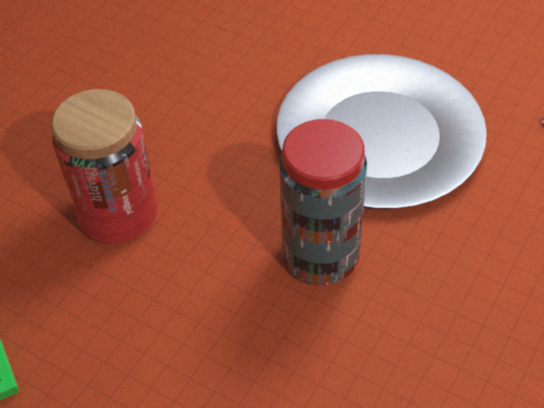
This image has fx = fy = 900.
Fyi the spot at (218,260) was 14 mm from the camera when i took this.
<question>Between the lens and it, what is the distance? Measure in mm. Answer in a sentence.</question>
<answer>I think there's been a mix-up: it looks like 818 mm, not 14 mm.</answer>
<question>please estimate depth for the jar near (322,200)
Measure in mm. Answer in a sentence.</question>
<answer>I'd say 698 mm.</answer>
